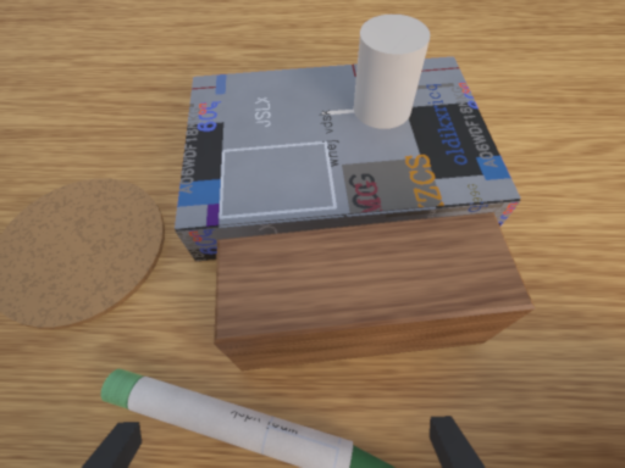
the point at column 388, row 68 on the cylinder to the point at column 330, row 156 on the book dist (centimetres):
5.3
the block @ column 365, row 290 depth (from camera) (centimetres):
14.1
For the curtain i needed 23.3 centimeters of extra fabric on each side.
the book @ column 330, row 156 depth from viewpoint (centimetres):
20.3
